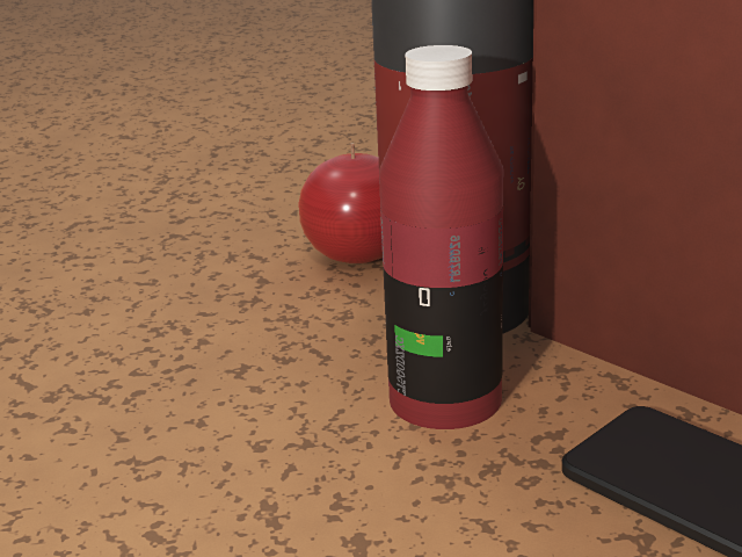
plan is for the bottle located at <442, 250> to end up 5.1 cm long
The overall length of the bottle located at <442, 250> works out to 18.6 cm.
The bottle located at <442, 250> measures 5.7 cm across.
